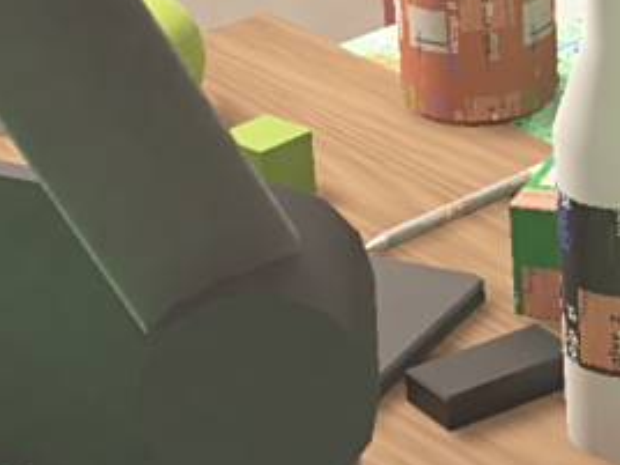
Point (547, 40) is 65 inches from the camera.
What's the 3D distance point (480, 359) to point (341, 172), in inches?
12.5 inches

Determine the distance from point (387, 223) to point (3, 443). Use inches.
13.9 inches

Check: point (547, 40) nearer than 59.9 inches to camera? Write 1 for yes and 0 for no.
0

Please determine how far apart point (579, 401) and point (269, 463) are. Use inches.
13.4 inches

